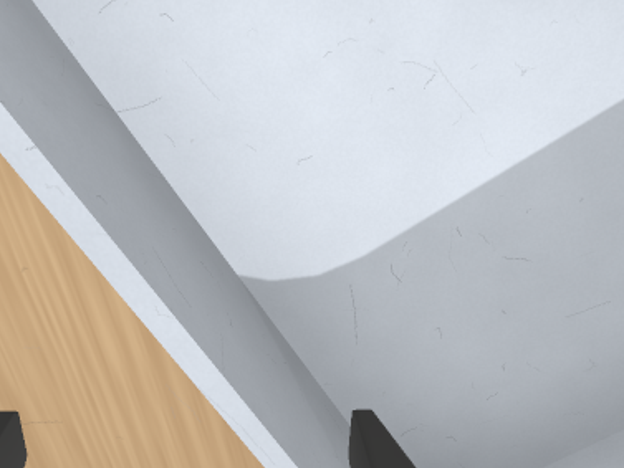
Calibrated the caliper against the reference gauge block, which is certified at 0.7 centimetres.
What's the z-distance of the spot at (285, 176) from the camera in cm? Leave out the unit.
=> 13.1
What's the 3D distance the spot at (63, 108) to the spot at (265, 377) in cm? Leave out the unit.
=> 6.8
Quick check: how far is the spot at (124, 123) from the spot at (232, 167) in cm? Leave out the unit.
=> 2.8
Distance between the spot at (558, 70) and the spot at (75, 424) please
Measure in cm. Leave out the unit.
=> 16.3
